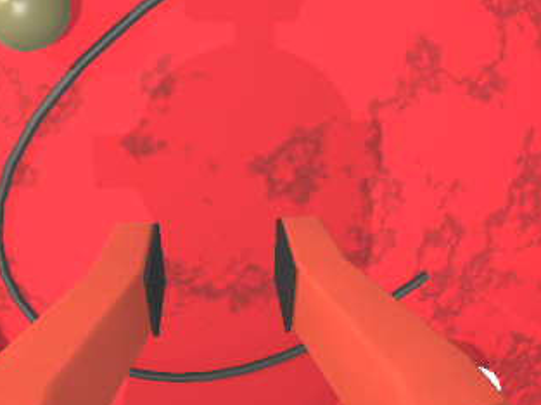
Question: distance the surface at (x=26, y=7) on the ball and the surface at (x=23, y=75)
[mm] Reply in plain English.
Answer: Just about 49 millimeters.

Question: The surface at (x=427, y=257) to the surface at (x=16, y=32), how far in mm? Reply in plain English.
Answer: Looks like 244 millimeters.

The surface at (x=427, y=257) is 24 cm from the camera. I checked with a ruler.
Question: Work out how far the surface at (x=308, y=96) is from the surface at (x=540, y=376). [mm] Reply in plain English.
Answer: It comes to 325 millimeters.

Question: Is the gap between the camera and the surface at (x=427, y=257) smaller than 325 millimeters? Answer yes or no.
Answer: yes

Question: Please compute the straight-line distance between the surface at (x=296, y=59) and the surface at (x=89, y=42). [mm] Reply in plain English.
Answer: It comes to 98 millimeters.

